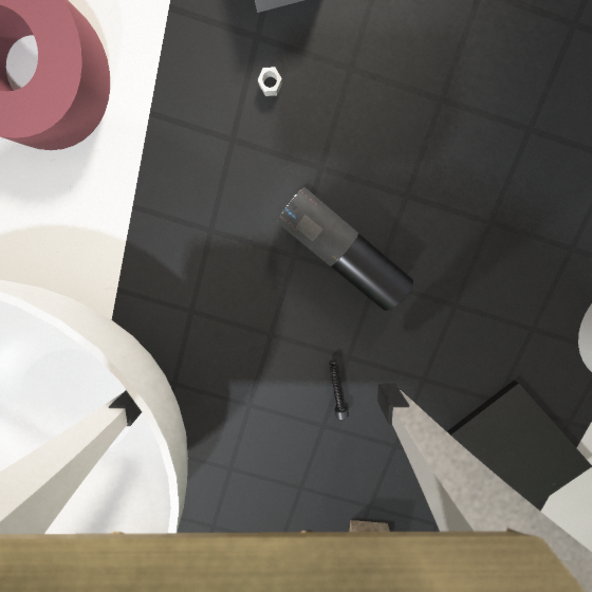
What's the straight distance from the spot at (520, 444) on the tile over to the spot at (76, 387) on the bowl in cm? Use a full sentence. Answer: The direct distance between the spot at (520, 444) on the tile and the spot at (76, 387) on the bowl works out to 26.1 centimetres.
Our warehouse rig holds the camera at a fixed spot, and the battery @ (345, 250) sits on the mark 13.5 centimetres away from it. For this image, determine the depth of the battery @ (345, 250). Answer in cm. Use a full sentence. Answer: Along the camera's viewing axis, the battery @ (345, 250) is 13.5 centimetres out.
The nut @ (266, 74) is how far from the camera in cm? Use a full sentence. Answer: In camera coordinates, the nut @ (266, 74) has a depth of 13.7 centimetres.
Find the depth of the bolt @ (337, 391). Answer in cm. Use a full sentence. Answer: The bolt @ (337, 391) is at a depth of 16.6 centimetres.
